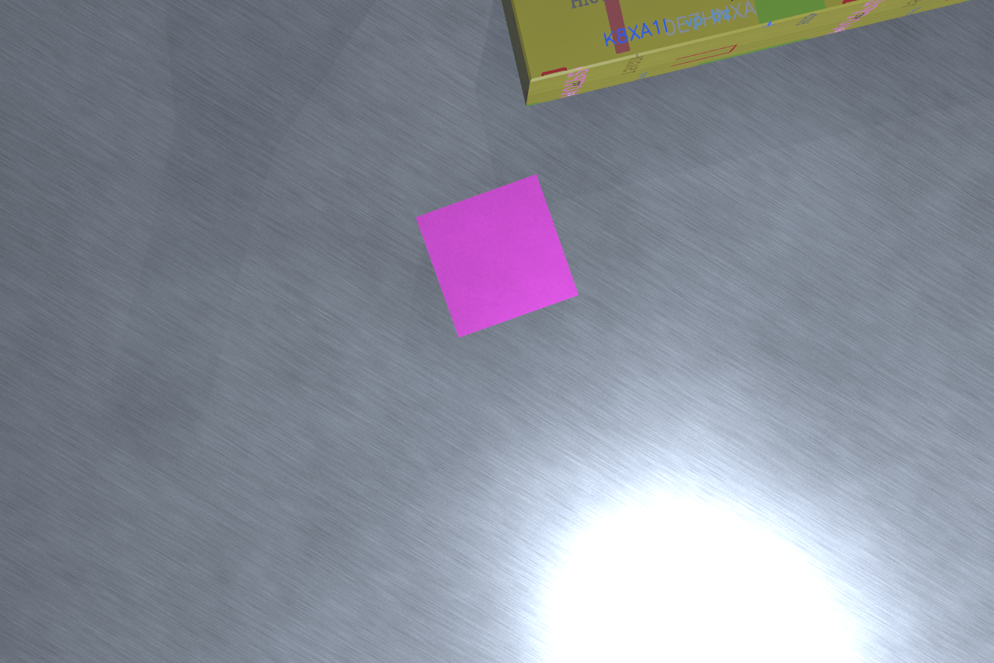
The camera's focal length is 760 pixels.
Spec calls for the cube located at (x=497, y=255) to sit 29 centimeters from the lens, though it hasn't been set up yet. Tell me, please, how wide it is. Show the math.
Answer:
Depth ≈ 24.8 cm
Edge pixels: (437, 277), (557, 234)
Apparent size = √((557 − 437)² + (277 − 234)²) = 127 px
Actual size = depth × apparent size ÷ focal length = 24.8 × 127 ÷ 760 = 4.1 cm
